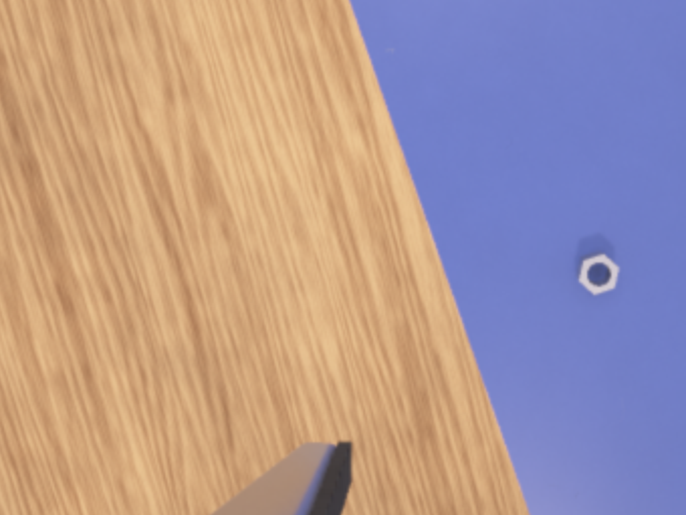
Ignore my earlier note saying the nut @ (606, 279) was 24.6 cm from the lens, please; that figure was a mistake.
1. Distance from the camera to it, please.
24.3 cm
